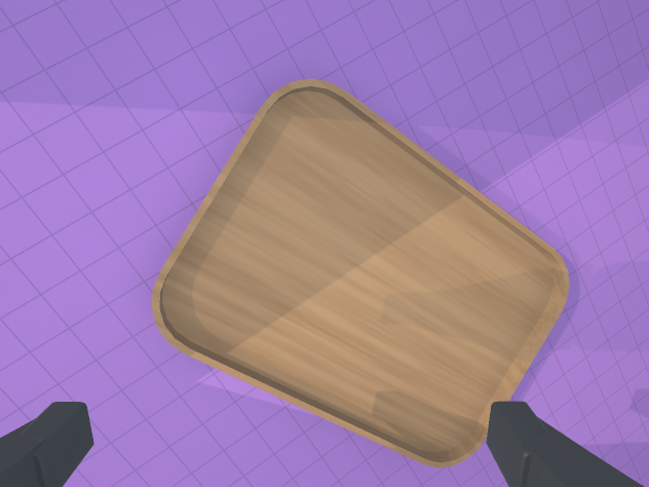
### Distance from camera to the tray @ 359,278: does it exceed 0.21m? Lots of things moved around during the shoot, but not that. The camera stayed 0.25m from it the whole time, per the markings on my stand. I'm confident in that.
yes

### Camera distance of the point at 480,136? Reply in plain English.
The point at 480,136 has a depth from the camera of 0.26m.

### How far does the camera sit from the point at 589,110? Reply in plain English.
Seen from the camera, the point at 589,110 lies at a depth of 0.28m.

